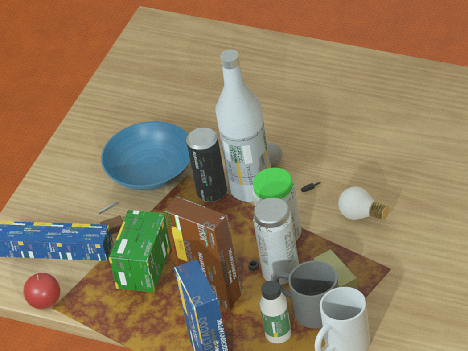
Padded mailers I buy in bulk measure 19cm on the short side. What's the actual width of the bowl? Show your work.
Distance from the camera ≈ 346.3 cm
Edges: (100, 159), (188, 152)
Size in the image = √((188 − 100)² + (159 − 152)²) = 88 px
Focal length ≈ 1980 px
Actual size = distance from the camera × size in the image / focal length = 346.3 × 88 / 1980 = 15.4 cm
